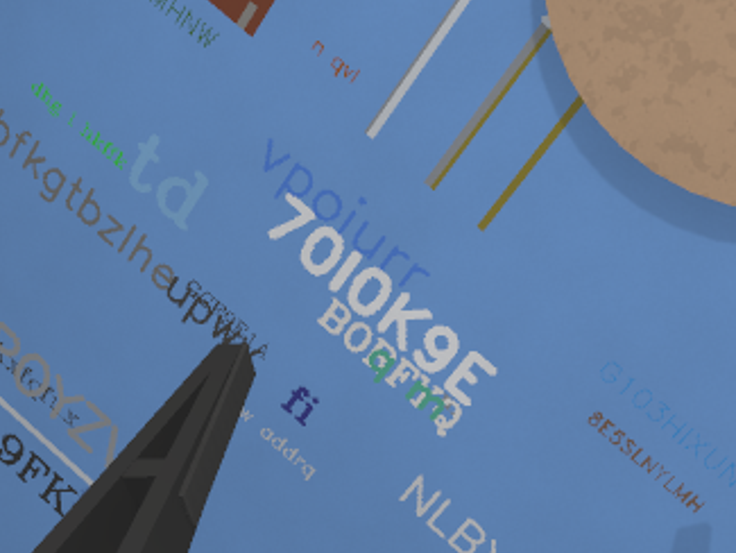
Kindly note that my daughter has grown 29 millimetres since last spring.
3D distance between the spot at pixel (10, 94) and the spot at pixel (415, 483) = 126 millimetres
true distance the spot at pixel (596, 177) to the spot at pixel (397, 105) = 42 millimetres
